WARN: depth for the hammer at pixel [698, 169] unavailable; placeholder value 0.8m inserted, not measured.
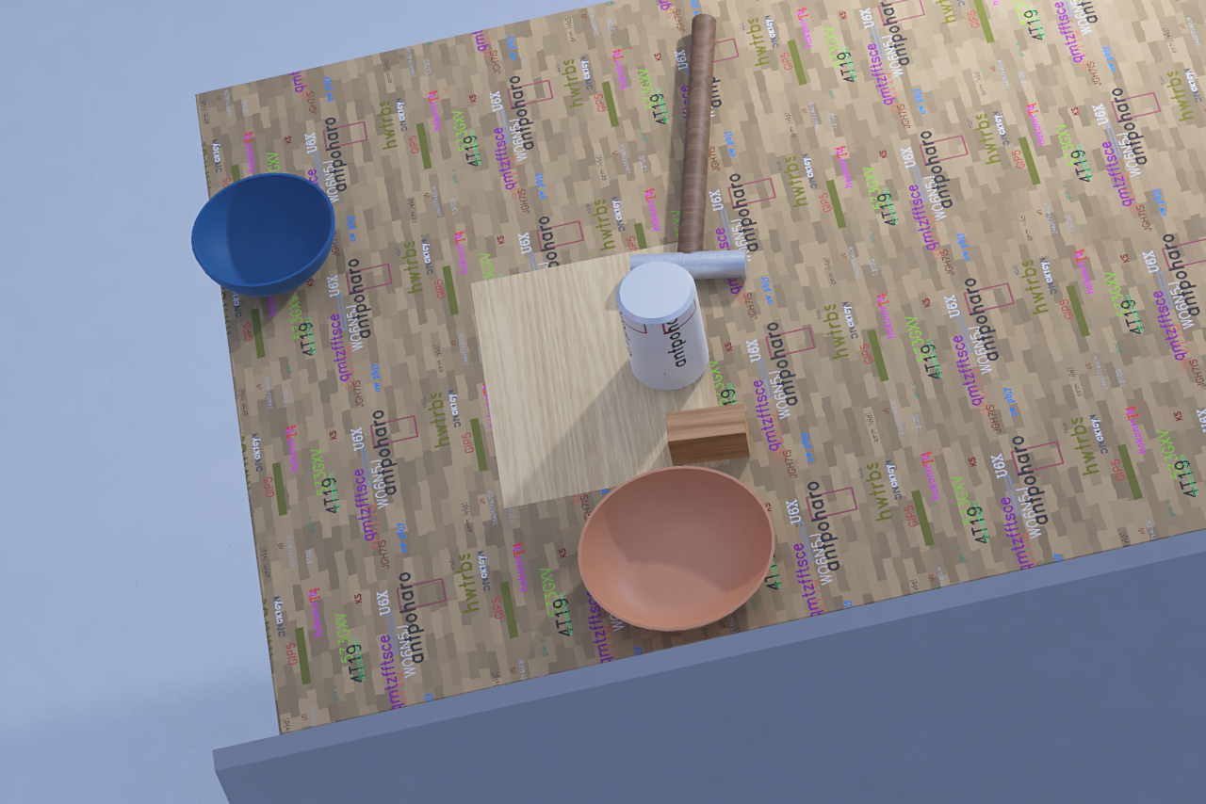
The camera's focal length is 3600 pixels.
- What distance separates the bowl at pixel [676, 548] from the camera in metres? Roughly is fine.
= 3.3
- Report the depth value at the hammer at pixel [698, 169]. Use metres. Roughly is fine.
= 3.5
